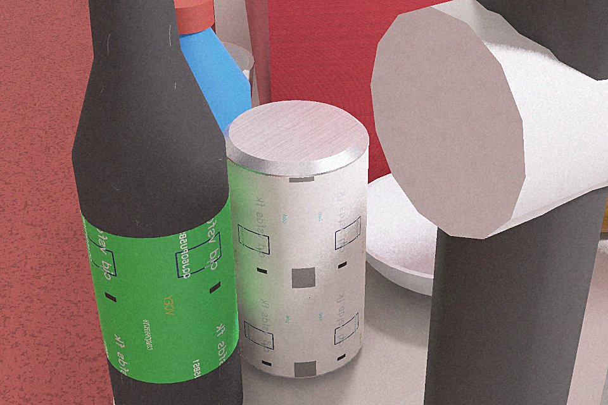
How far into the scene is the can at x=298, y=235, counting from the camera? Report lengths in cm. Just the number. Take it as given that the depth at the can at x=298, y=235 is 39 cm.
39
